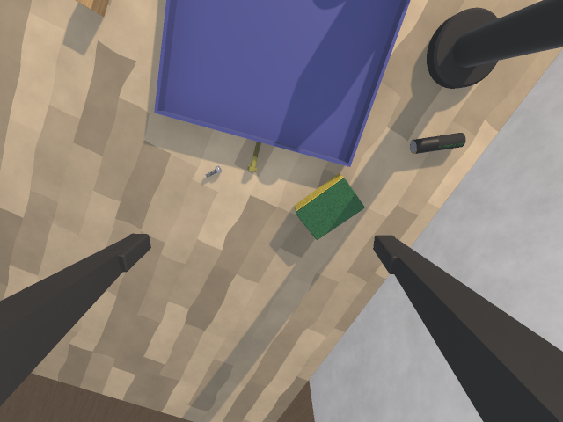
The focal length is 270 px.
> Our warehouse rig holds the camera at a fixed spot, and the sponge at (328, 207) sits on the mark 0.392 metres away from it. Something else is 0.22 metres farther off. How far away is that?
0.612 metres
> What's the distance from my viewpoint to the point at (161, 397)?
0.567 metres
